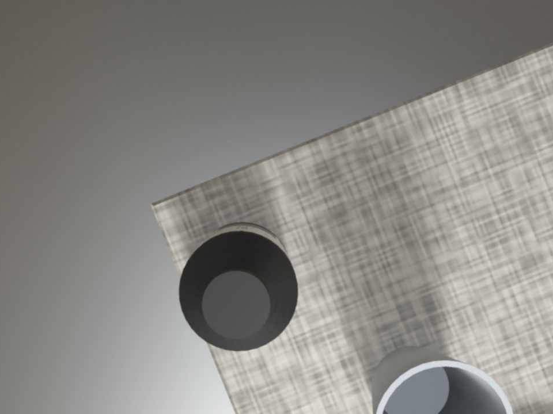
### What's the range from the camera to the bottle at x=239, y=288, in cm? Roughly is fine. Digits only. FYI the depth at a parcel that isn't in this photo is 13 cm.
46

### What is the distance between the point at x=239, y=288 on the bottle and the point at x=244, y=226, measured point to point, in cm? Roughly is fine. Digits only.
12

